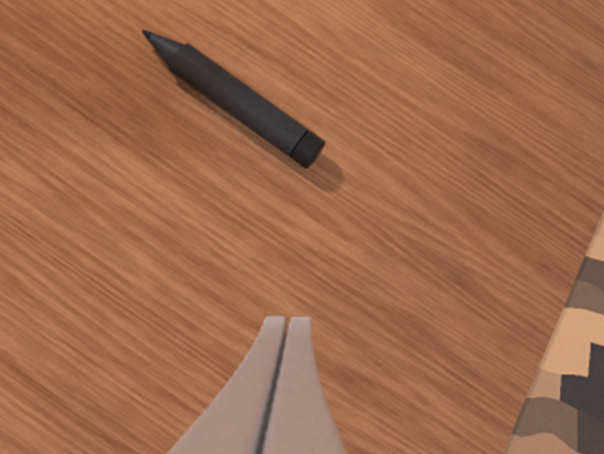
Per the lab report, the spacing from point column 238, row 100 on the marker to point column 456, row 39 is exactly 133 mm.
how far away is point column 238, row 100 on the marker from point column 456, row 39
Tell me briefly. From what you told me, 133 mm.
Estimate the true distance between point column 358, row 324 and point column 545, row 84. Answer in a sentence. I get 175 mm.
